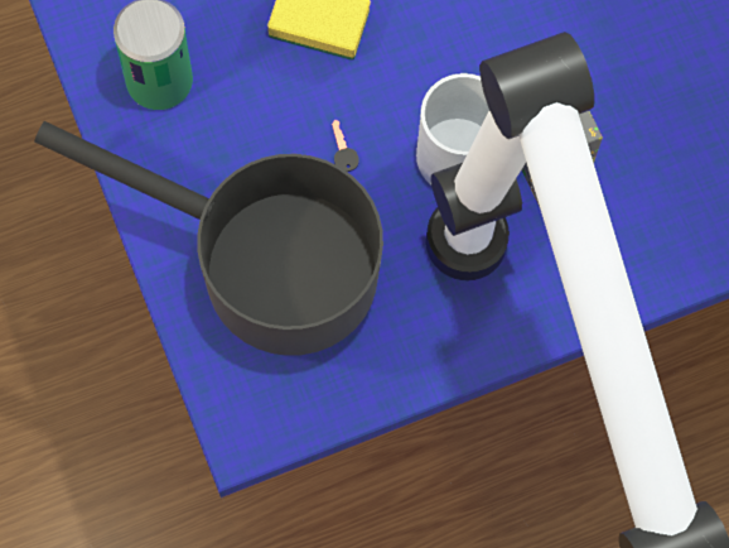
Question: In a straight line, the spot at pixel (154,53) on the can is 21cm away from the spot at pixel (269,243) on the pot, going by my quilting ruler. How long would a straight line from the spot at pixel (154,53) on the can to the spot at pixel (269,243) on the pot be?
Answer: From what you told me, 21cm.

